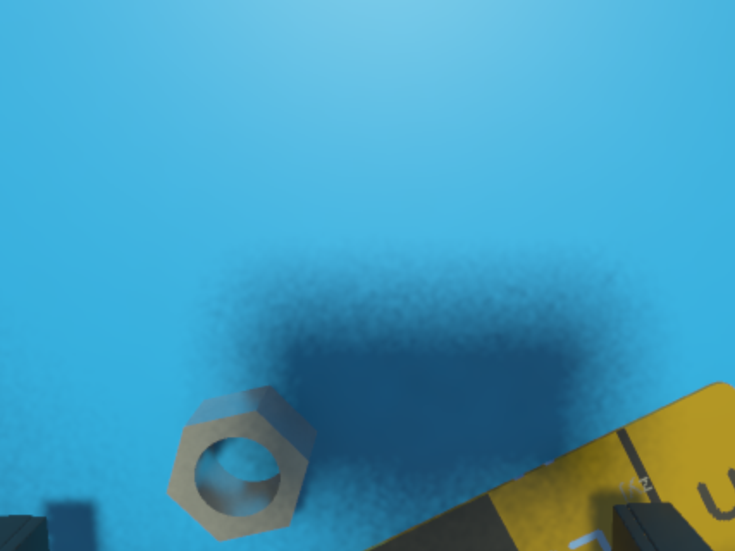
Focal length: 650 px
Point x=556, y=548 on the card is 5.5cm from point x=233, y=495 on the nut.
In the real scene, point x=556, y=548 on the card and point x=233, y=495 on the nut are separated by 5.5cm, point to point.
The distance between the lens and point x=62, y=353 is 11cm.
